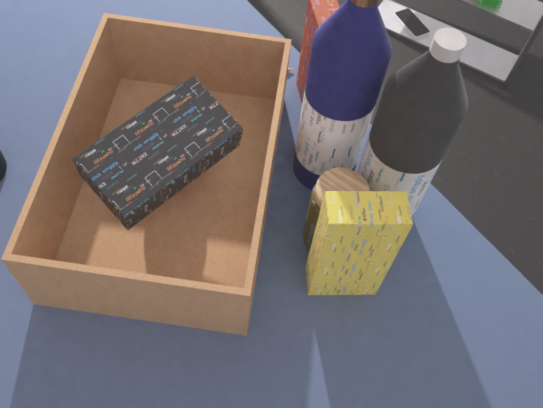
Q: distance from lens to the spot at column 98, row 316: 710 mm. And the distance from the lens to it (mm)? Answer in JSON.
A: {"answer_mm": 710}
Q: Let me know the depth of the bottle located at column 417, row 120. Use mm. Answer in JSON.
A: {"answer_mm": 590}
